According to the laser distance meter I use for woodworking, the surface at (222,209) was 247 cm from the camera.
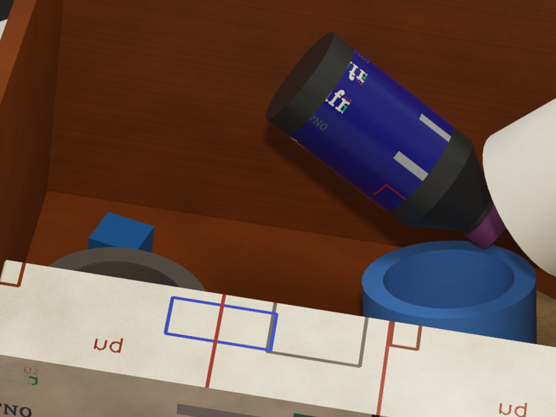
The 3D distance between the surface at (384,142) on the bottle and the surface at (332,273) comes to 24 cm.
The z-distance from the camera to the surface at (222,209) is 247 cm.
